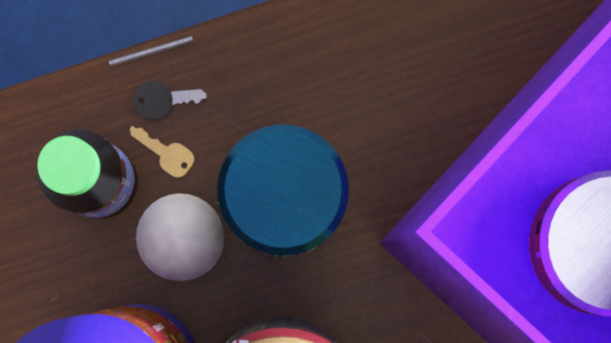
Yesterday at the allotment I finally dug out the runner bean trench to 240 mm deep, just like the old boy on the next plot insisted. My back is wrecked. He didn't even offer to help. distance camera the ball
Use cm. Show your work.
Real span ≈ 5.0 cm
Endpoints: (136, 237), (224, 237)
Span in pixels = 224 - 136 = 88 px
Focal length ≈ 1030 px
Distance from the camera = focal length × real span / span in pixels = 1030 × 5.0 / 88 = 58.5 cm
